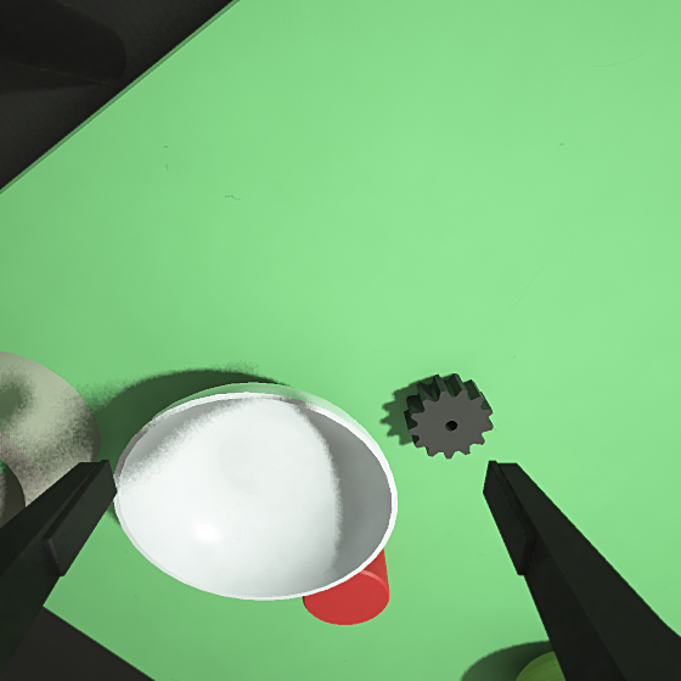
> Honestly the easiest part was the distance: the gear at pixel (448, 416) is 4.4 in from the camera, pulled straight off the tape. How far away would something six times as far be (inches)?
26.4
